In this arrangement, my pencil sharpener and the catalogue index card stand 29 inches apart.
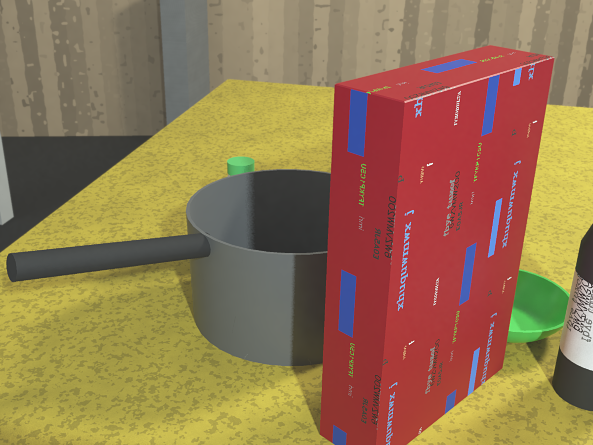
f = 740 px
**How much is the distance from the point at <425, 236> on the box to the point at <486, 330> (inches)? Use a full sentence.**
The point at <425, 236> on the box and the point at <486, 330> are 6.4 inches apart.

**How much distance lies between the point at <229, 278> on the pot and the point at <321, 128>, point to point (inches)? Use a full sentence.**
As the crow flies, the point at <229, 278> on the pot to the point at <321, 128> is 27.5 inches.

